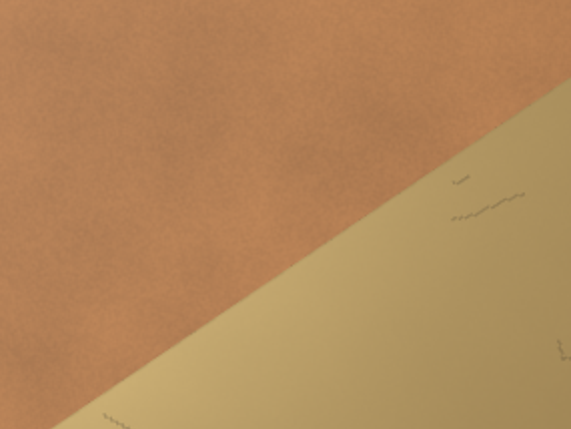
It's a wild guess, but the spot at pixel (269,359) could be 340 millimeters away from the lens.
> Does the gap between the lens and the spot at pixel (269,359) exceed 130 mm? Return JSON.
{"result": true}
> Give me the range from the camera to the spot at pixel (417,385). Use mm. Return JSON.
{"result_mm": 172}
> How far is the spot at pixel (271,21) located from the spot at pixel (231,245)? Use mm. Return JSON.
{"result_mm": 39}
